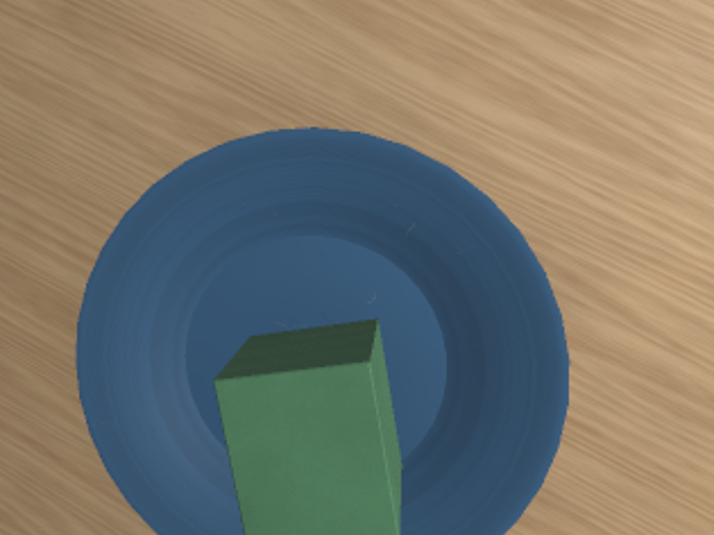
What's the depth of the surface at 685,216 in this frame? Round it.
27 cm
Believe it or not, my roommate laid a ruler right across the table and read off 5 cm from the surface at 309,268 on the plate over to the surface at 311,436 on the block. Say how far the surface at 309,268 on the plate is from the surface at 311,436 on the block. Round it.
5 cm
